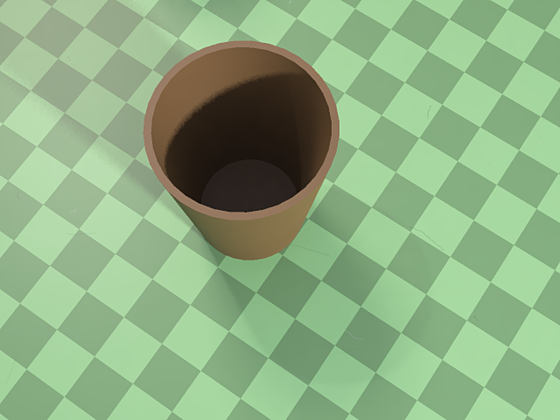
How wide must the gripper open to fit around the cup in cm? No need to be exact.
7 cm
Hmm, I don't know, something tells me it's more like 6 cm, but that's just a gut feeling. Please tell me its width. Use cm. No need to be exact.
7 cm
